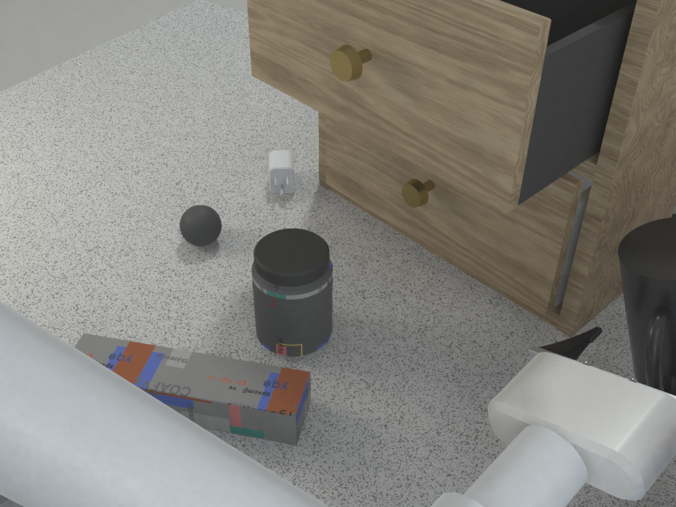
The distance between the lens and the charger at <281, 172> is 35.9 inches.
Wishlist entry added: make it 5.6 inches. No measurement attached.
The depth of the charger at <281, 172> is 35.9 inches.
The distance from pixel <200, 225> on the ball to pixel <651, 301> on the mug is 17.6 inches.
